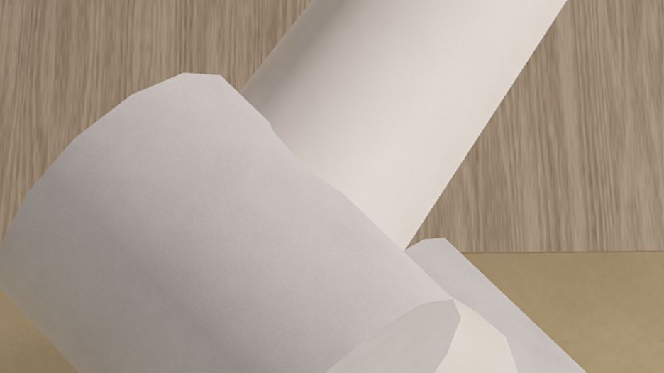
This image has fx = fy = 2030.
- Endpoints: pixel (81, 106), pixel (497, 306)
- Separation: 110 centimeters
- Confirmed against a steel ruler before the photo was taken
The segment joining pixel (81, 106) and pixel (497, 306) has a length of 110 centimeters.
